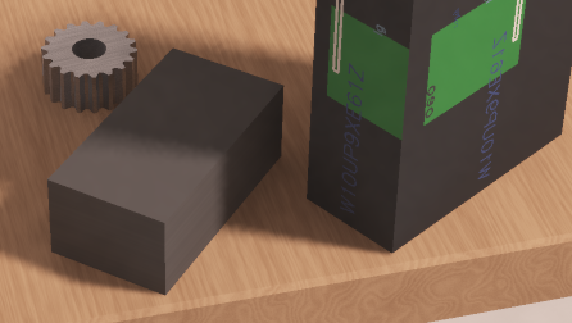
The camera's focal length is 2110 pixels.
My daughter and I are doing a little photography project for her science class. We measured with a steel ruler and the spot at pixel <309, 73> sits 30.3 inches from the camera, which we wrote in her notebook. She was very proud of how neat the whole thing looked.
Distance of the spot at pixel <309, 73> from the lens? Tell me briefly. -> It's 30.3 inches.
